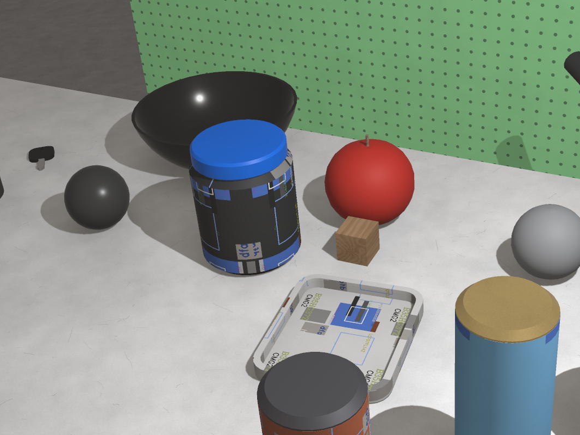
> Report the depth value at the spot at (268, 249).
73.4cm
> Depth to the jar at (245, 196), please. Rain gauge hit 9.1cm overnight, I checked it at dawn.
70.4cm
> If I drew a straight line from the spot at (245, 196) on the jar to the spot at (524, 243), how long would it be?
21cm
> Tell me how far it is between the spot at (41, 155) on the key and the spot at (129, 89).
251.9cm
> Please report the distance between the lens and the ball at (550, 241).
67.5cm
